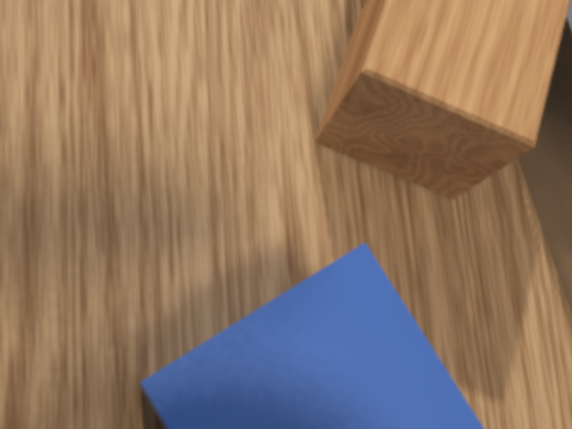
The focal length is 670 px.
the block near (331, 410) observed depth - 11.5 cm
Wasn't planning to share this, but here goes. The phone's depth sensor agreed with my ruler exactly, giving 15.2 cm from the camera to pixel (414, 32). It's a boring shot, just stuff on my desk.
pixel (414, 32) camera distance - 15.2 cm
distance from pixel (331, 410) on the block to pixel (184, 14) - 12.2 cm
